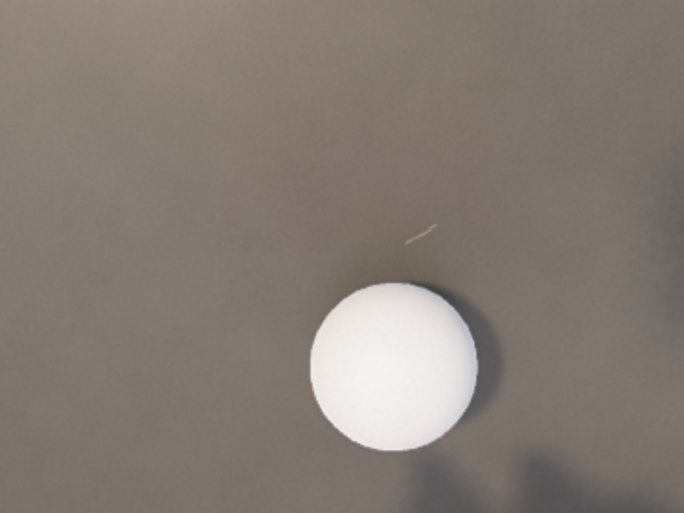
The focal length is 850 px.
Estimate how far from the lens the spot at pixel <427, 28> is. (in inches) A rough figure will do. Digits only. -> 8
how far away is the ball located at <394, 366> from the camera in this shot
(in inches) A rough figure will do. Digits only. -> 7
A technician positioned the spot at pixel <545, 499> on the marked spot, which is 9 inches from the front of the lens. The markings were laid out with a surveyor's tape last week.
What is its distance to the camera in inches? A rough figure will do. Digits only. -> 9
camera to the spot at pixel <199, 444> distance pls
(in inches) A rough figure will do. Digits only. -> 9
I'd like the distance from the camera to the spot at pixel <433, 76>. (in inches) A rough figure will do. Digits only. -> 7
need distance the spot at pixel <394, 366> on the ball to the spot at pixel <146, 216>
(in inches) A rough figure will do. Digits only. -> 3
